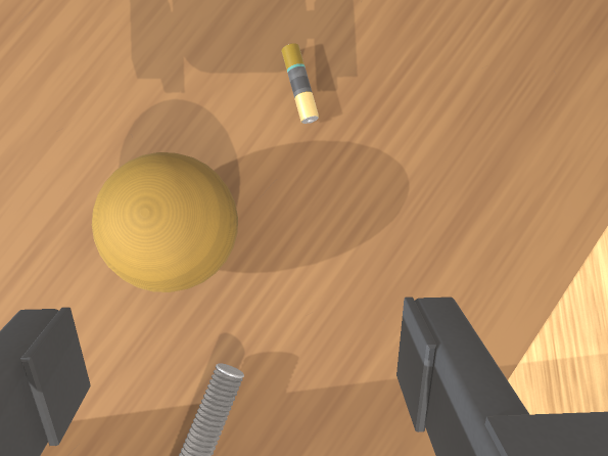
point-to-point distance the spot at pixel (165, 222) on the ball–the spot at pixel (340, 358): 0.122 meters
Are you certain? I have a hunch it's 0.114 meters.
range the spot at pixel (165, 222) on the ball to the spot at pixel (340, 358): 0.122 meters
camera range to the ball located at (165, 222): 0.179 meters
